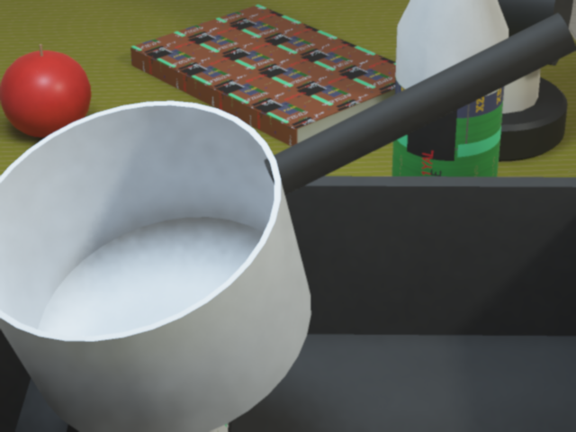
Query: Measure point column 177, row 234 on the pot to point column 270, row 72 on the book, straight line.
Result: 48 centimetres.
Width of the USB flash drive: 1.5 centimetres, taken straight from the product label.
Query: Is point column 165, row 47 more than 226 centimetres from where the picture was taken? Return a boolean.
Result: False
